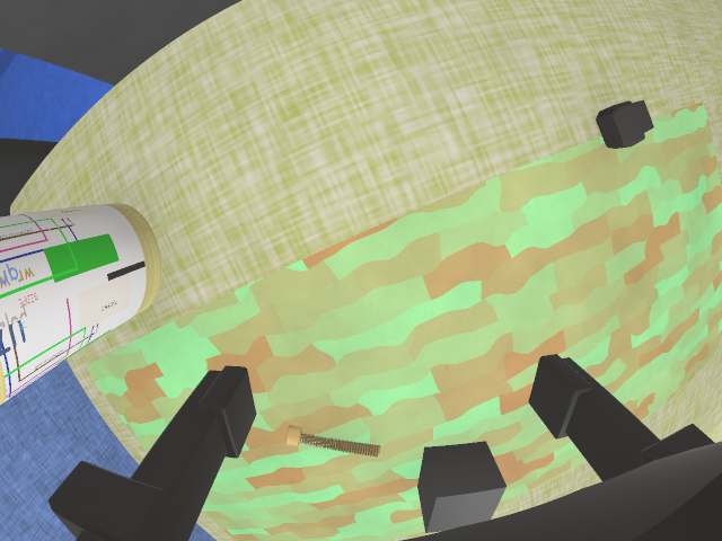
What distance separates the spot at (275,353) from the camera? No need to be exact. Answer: 0.16 m.
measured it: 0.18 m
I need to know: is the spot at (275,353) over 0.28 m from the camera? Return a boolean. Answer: False
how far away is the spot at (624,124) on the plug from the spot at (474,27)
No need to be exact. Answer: 0.1 m.
